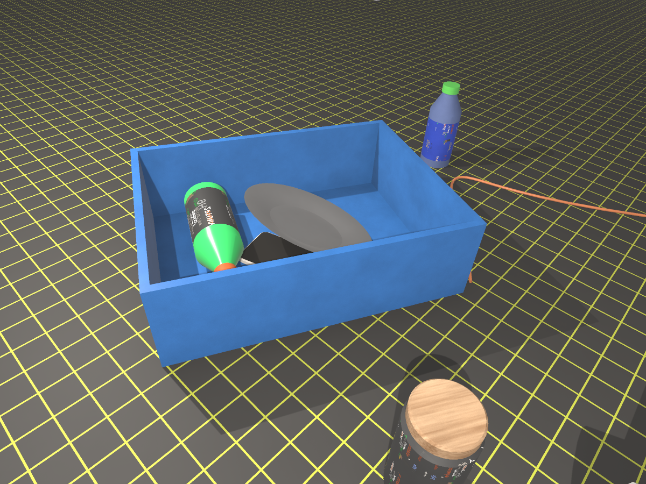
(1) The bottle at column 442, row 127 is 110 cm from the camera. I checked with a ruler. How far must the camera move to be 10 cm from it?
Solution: That comes to 100 cm.
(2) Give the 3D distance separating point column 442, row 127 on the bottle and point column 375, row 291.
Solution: I get 54.8 cm.
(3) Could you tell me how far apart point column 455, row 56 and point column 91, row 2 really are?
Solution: It comes to 181 cm.
